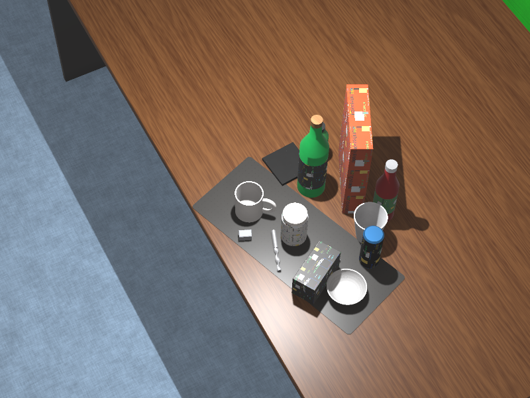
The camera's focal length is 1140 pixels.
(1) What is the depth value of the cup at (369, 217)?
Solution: 2.99 meters
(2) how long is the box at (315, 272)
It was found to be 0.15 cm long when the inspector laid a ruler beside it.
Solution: 0.15 cm can't be right. It looks like about 0.15 meters.
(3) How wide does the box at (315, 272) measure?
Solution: 0.07 meters
